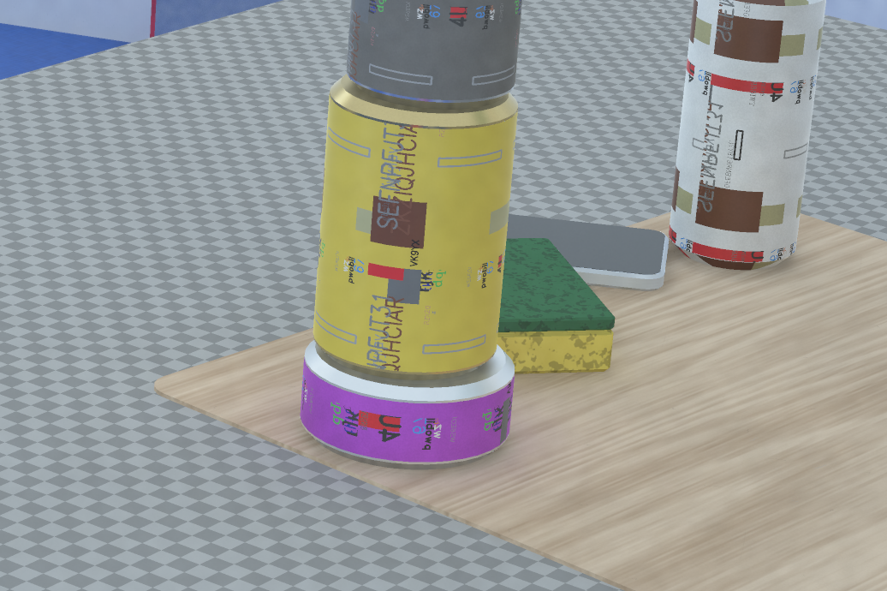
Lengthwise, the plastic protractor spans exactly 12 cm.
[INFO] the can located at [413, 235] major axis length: 11 cm
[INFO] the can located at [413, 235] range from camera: 128 cm
